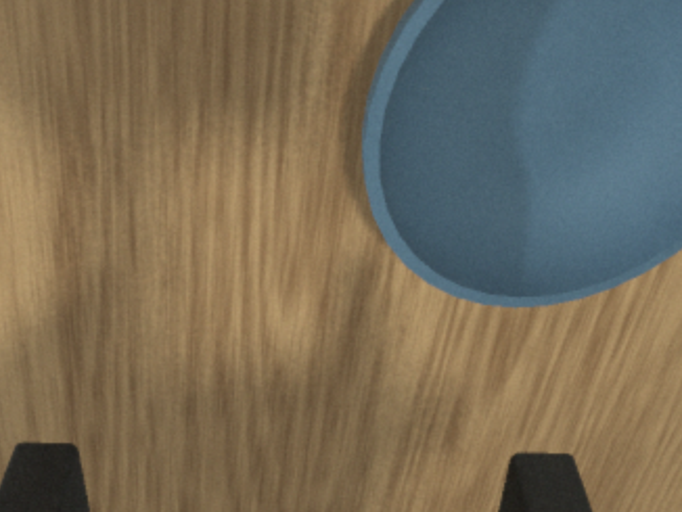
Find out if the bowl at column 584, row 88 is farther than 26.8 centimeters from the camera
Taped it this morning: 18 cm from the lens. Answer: No.
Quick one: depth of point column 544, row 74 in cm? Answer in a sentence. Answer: The depth is 17.5 centimeters.
